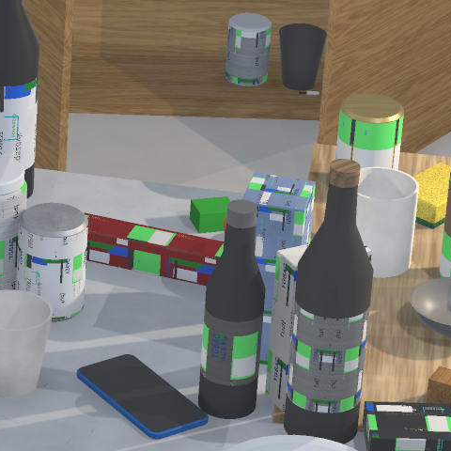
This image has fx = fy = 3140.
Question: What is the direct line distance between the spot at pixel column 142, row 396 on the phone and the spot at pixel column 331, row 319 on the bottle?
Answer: 0.24 m.

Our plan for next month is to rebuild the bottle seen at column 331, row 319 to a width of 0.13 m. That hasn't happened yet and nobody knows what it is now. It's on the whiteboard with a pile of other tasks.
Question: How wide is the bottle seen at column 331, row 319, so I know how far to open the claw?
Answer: 0.07 m.

